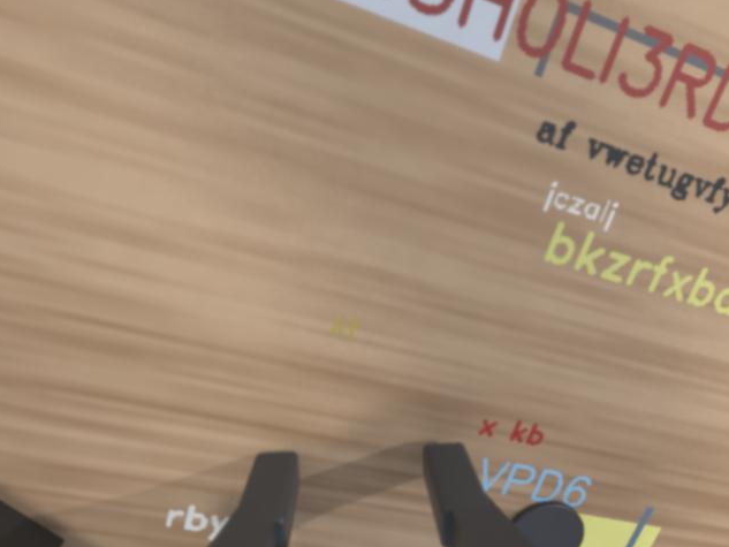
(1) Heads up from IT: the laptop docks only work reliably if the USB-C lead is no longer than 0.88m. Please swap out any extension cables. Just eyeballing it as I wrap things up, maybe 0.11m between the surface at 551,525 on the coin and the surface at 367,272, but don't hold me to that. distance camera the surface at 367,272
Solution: 0.089m.
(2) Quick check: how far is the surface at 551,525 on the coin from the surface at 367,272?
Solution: 0.094m.
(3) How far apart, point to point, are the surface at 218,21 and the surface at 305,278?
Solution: 0.054m.
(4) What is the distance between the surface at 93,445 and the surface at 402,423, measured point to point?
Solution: 0.076m.
